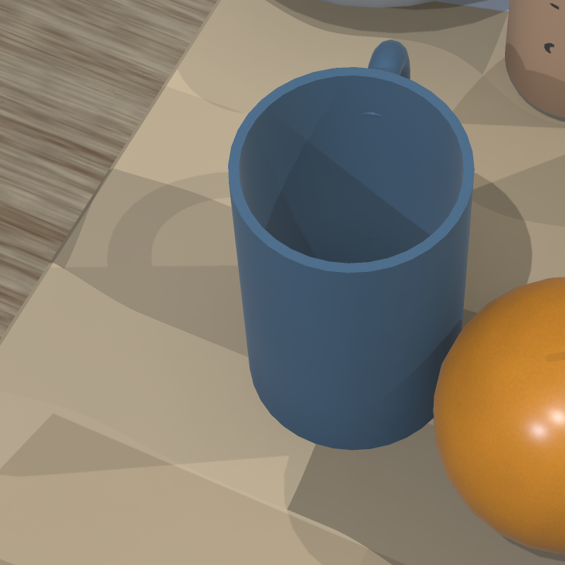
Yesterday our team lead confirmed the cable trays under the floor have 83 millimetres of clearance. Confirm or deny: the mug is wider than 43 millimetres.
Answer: Yes
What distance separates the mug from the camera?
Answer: 639 millimetres
